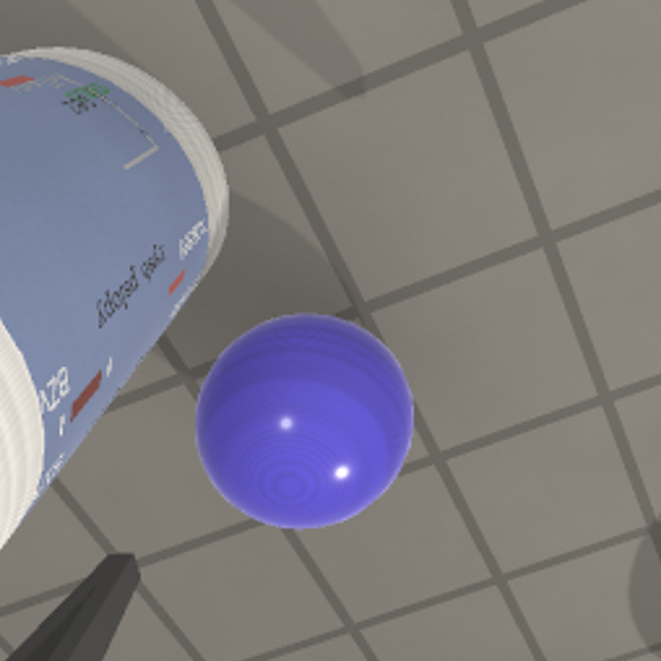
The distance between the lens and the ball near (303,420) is 13 cm.
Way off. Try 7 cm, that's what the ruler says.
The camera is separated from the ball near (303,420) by 7 cm.
